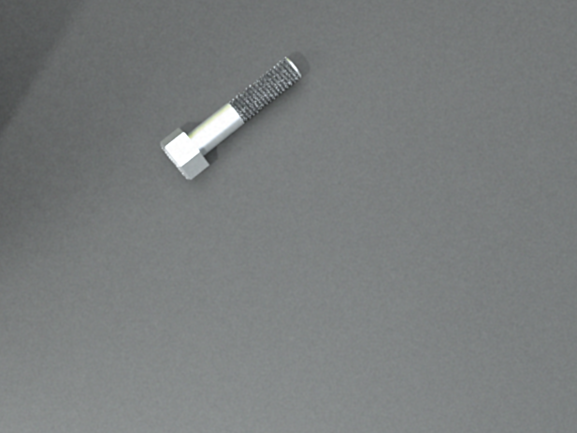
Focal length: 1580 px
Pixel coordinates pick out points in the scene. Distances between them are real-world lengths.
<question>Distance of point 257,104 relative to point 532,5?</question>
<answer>0.055 meters.</answer>
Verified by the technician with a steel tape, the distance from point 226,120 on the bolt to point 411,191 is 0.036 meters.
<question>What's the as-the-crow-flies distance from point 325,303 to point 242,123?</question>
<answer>0.036 meters.</answer>
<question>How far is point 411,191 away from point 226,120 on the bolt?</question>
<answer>0.036 meters.</answer>
